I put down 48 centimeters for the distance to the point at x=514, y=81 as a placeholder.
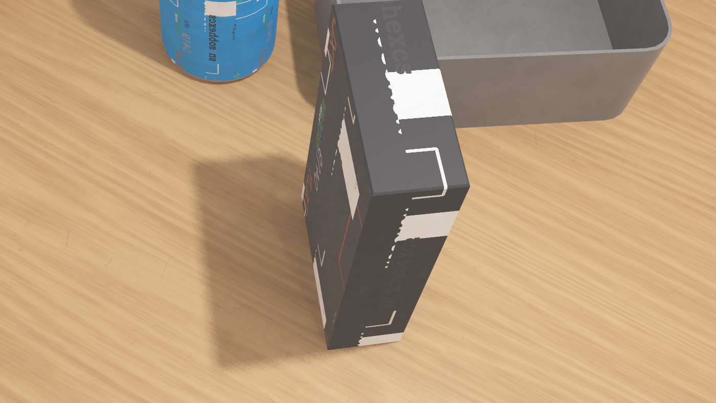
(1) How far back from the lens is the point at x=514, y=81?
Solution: 55.2 centimeters.
